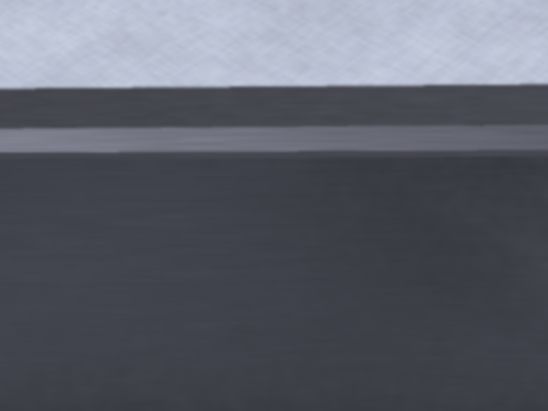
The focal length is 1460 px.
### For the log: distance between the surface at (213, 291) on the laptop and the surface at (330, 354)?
Around 4.6 cm

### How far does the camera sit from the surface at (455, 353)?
Around 39 cm

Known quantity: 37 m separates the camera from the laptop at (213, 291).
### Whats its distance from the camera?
That 37 m doesn't fit this picture. I'd estimate 36.6 cm.

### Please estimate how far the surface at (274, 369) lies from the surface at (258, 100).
Around 25.5 cm

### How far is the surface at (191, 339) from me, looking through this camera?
Around 39 cm

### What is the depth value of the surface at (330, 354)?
Around 39.4 cm

